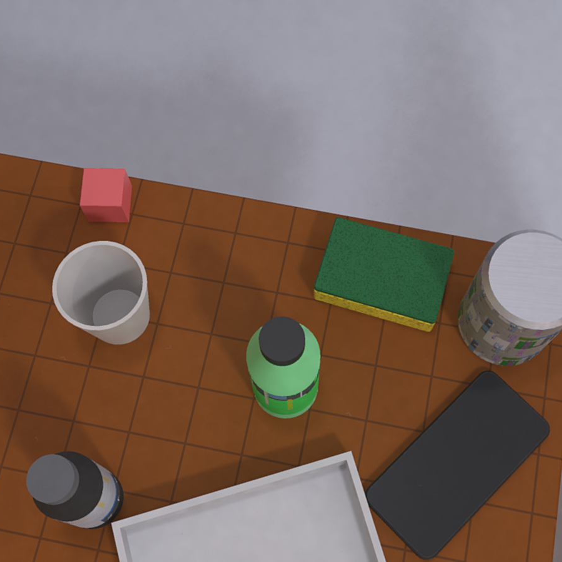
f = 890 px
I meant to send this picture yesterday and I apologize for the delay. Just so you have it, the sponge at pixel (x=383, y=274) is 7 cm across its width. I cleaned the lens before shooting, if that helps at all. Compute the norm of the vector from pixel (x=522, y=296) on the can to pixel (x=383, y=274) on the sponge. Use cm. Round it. 13 cm
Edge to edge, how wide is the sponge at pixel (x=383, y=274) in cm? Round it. The stated value is 7 cm.
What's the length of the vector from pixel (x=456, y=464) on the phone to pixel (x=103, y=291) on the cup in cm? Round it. It comes to 32 cm.
